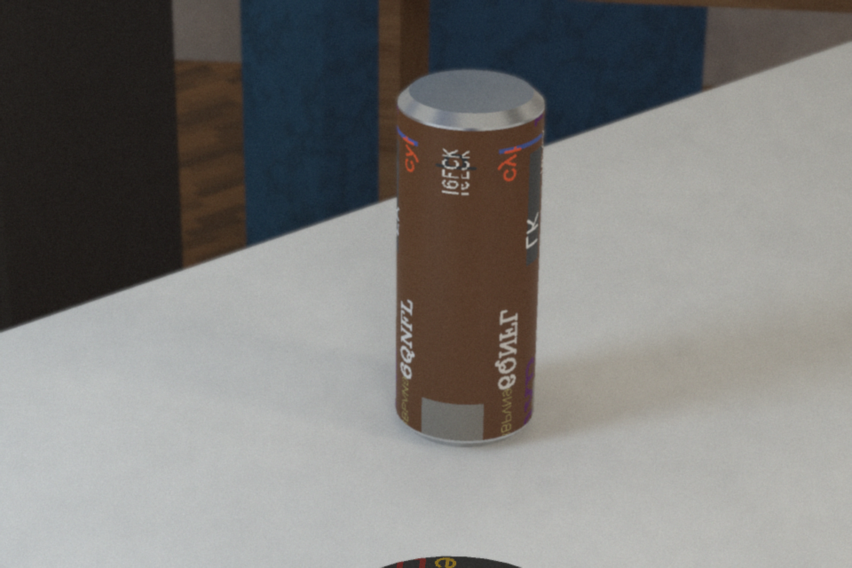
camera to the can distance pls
About 0.77 meters
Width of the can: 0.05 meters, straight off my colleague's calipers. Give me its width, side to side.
0.05 meters
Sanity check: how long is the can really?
About 0.13 meters
